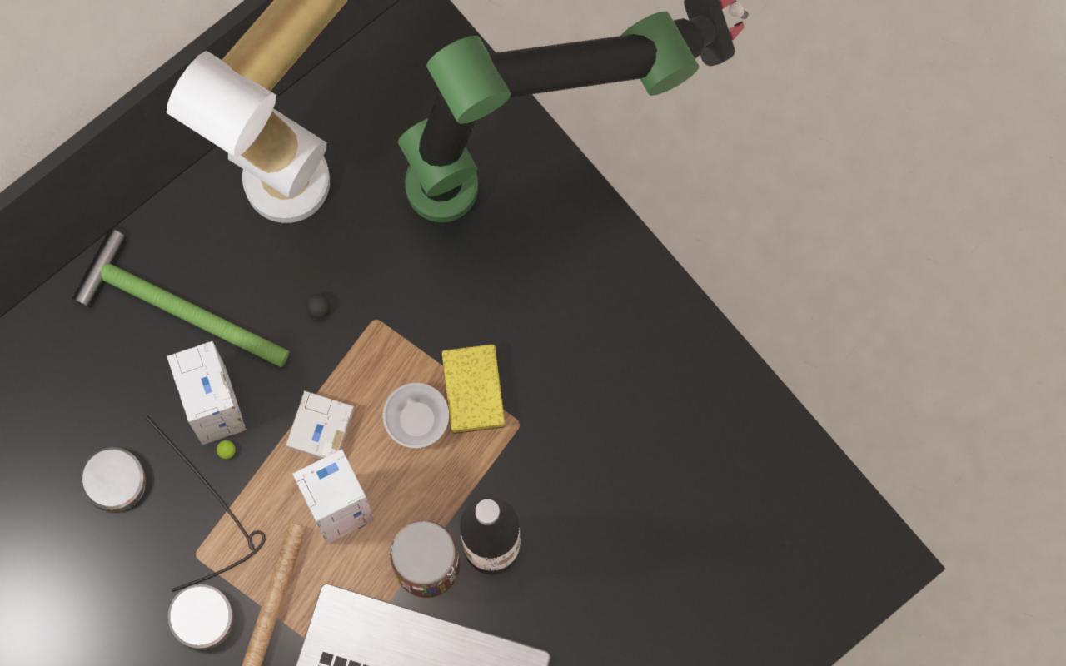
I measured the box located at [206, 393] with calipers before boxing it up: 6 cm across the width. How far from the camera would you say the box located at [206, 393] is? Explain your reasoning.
Physical span ≈ 6.0 cm (your figure)
Endpoints: (181, 401), (230, 385)
Span in the image = sqrt((230 - 181)^2 + (401 - 385)^2) = 52 px
Focal length ≈ 3240 px
Depth = focal length * physical span / span in the image = 3240 * 6.0 / 52 = 373.8 cm
